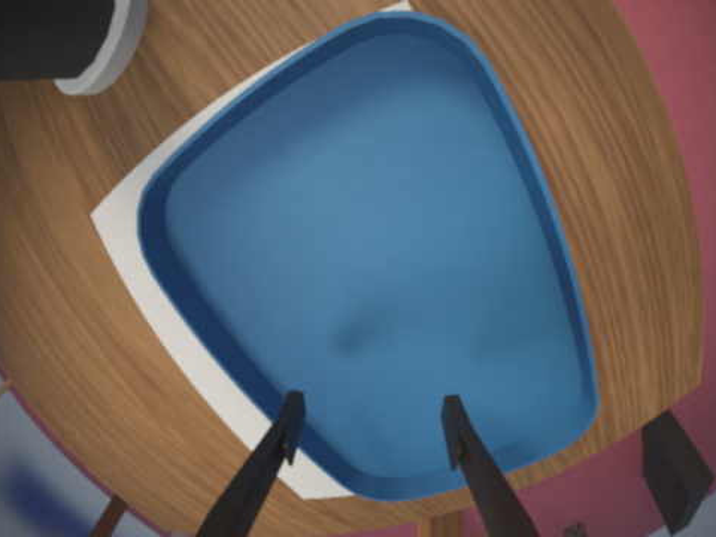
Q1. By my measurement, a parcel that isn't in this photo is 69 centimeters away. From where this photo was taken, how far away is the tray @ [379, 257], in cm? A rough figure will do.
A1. about 16 centimeters

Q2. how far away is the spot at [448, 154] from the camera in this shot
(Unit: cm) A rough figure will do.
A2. about 14 centimeters

